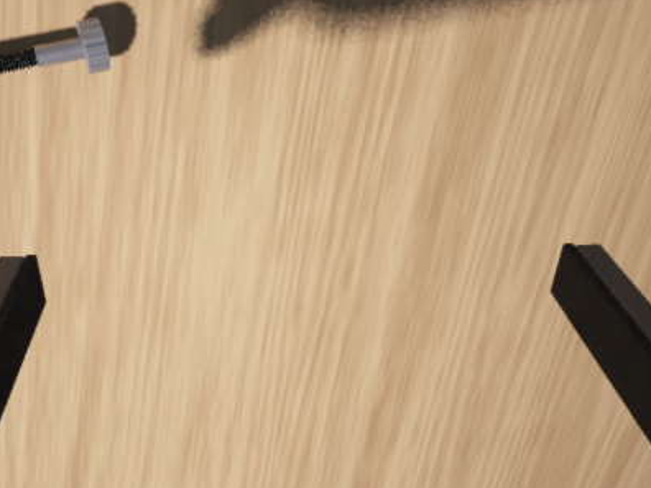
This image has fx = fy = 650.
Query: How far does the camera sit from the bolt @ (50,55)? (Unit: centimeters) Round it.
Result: 16 centimetres, roughly.
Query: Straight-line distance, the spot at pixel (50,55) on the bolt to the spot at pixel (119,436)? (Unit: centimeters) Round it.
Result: It comes to 14 centimetres.
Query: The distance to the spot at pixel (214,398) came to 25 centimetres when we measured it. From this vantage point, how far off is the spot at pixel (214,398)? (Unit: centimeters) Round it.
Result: The depth is 25 centimetres.
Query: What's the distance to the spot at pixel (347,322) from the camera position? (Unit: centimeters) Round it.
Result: Depth: 26 centimetres.
